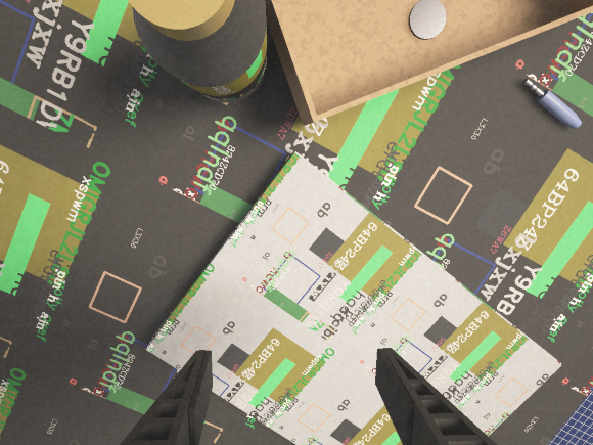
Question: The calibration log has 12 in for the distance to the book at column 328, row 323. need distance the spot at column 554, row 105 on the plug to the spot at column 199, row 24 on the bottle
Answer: 10.5 in

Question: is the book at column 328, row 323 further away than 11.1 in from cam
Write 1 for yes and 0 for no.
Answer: 1

